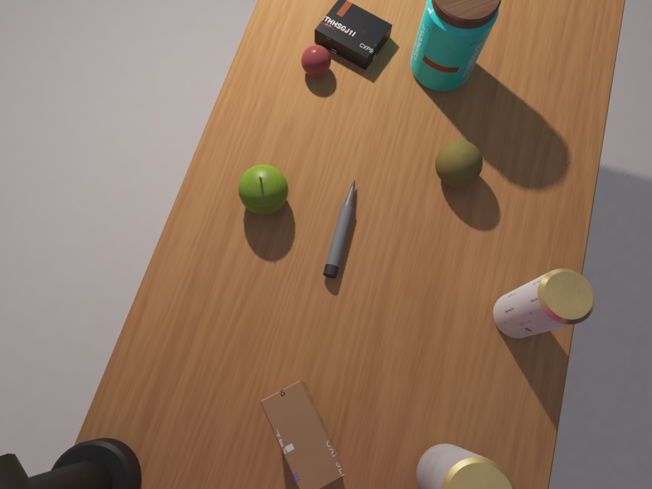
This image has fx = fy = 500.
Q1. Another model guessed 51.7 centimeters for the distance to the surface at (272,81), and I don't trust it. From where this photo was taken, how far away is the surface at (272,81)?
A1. 67.6 centimeters

